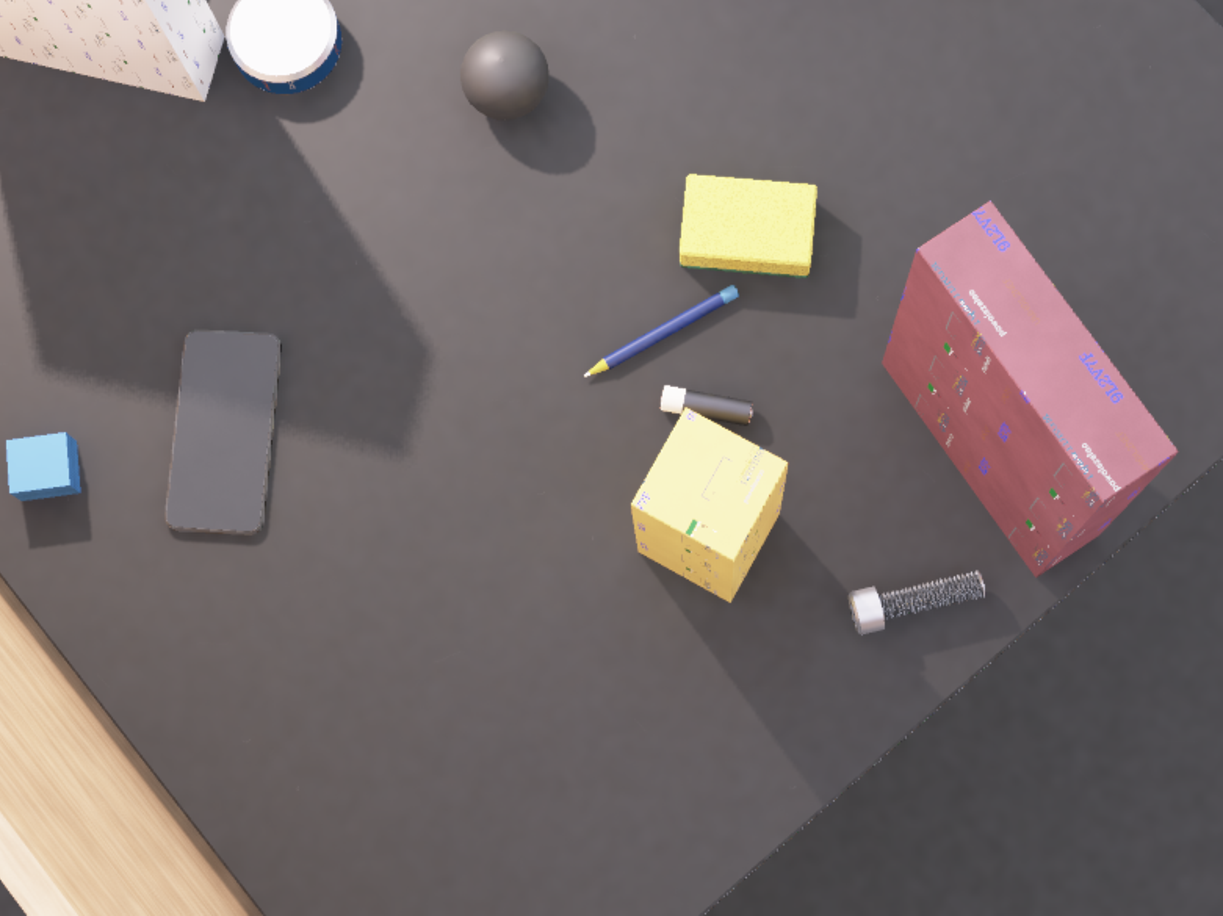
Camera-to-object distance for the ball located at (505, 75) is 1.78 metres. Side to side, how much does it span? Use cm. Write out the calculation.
Distance ≈ 178.0 cm (given)
Opposite edges: (461, 75), (548, 75)
Span in pixels = 548 - 461 = 87 px
Focal length ≈ 2410 px
Actual span = distance * span in pixels / focal length = 178.0 * 87 / 2410 = 6.4 cm
